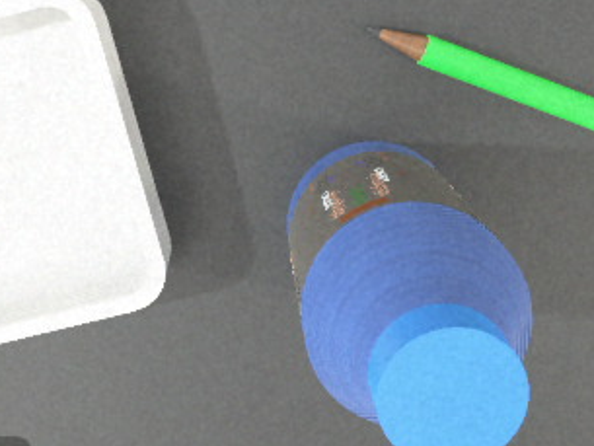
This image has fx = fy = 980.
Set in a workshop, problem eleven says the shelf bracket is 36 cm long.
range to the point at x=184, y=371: 32.3 cm
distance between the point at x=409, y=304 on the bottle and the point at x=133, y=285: 11.8 cm
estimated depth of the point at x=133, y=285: 29.7 cm
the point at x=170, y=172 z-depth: 30.4 cm
